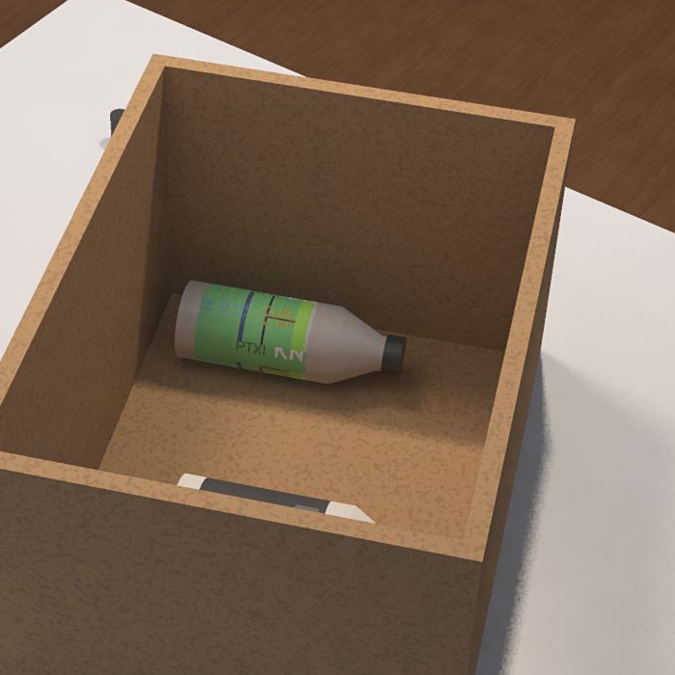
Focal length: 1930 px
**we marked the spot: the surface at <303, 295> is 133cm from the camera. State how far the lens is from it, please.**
133cm

